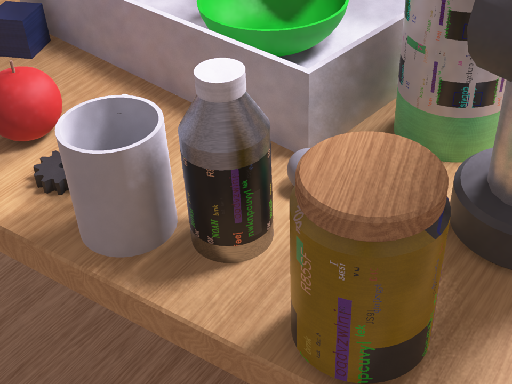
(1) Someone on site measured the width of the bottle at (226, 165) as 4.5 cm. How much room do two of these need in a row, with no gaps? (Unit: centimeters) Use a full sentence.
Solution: That would be 9 cm.
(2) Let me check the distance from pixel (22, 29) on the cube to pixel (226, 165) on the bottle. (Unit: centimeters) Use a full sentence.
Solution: A string stretched from pixel (22, 29) on the cube to pixel (226, 165) on the bottle would measure 30.4 cm.
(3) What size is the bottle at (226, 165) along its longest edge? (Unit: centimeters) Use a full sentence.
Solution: The longest visible dimension of the bottle at (226, 165) is 11 cm.
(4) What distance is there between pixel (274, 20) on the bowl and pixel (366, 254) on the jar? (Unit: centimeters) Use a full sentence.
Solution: The 3D distance between pixel (274, 20) on the bowl and pixel (366, 254) on the jar comes to 38.3 cm.
